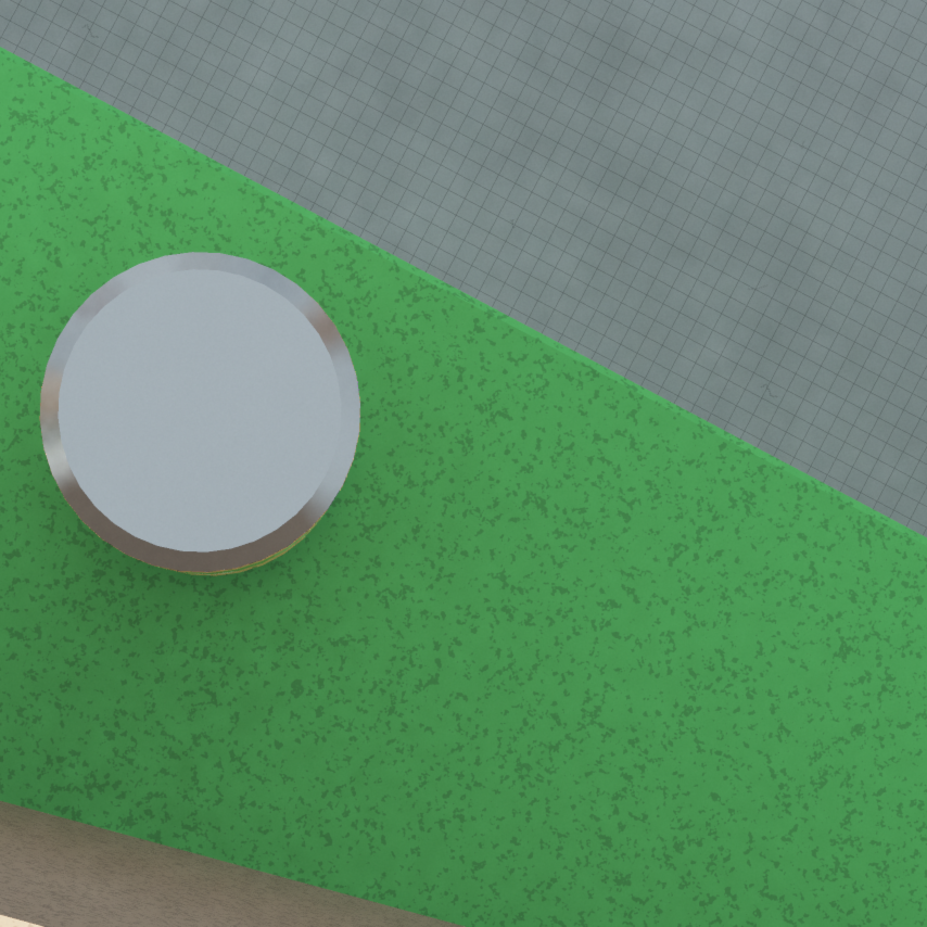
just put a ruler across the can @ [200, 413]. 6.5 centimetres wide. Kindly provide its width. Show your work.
True span = 6.5 cm (your figure)
There's nothing to calculate: the width is 6.5 cm.
